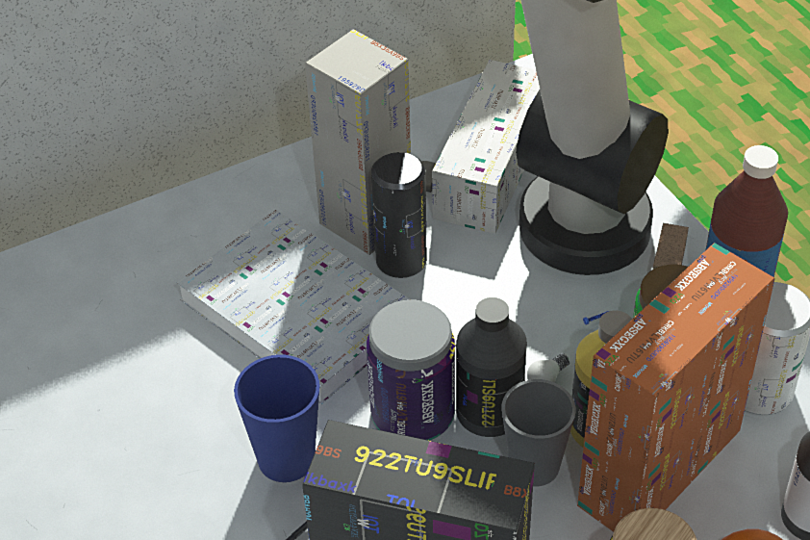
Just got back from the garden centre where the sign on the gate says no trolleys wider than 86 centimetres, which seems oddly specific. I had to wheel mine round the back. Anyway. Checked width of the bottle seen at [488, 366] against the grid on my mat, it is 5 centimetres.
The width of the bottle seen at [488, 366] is 5 centimetres.
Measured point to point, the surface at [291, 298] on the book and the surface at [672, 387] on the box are 36 centimetres apart.
